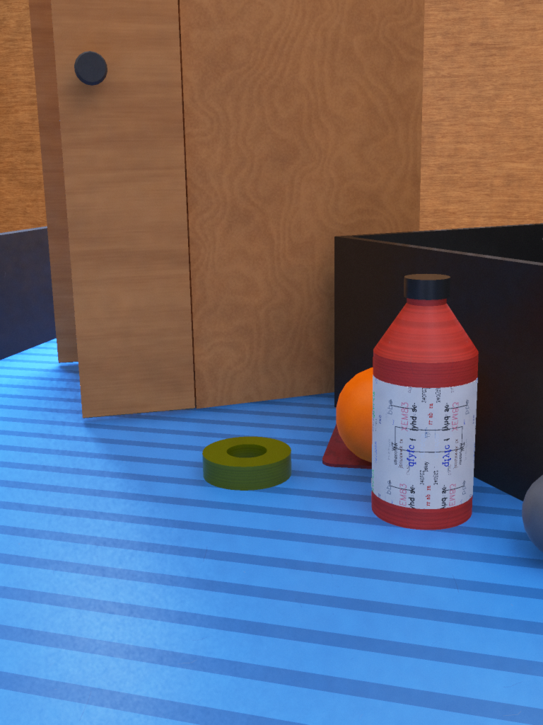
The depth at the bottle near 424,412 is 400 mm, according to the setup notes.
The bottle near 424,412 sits 400 mm from the camera.
